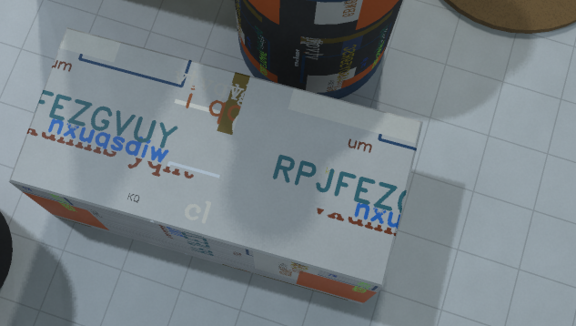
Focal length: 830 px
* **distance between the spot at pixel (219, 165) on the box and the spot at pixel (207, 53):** 101 mm
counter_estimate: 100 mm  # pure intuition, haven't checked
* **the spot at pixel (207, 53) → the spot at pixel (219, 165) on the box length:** 101 mm
